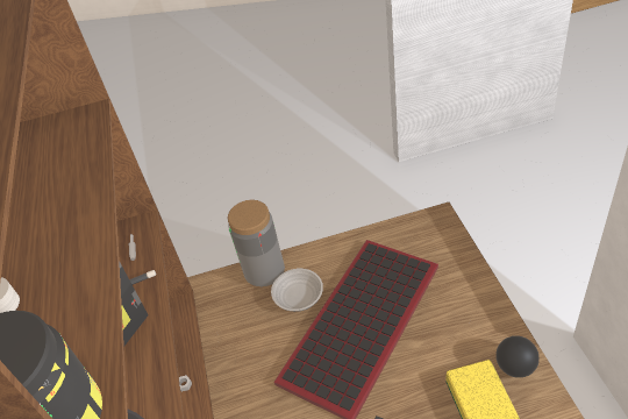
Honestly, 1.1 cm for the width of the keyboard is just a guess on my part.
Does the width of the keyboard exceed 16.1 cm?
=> No
